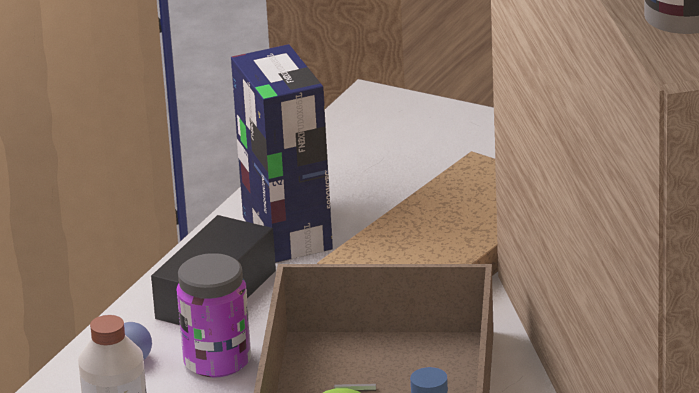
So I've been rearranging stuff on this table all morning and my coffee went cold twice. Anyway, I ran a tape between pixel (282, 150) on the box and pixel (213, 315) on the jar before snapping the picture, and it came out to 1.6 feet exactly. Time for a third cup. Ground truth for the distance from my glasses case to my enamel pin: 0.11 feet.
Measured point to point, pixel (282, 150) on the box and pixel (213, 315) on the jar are 1.6 feet apart.
